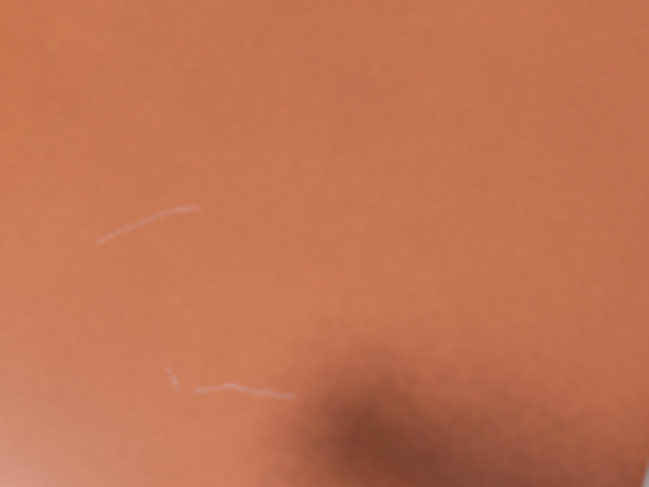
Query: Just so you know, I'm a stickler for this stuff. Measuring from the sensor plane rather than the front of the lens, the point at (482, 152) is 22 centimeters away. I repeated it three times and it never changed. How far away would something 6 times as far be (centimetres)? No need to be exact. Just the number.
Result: 132
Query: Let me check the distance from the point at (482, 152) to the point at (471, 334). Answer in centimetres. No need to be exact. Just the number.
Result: 4
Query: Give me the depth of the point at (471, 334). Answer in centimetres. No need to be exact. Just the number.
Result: 21
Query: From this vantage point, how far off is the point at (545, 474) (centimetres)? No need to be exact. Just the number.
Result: 21
